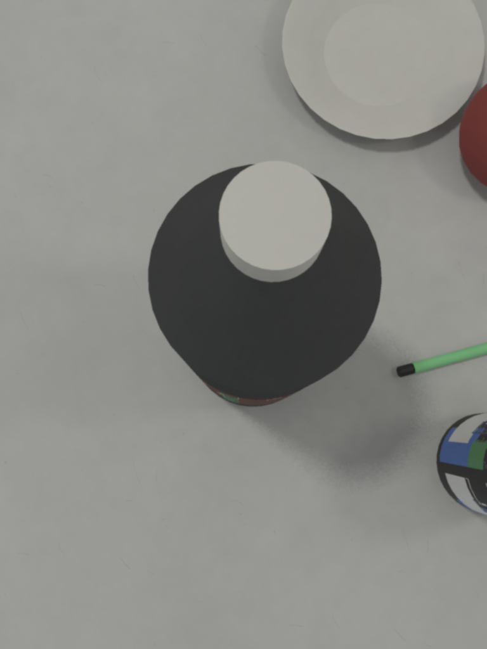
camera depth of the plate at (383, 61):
52cm.
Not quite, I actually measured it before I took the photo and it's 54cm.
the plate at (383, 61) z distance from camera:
54cm.
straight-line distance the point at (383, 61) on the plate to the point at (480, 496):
33cm.
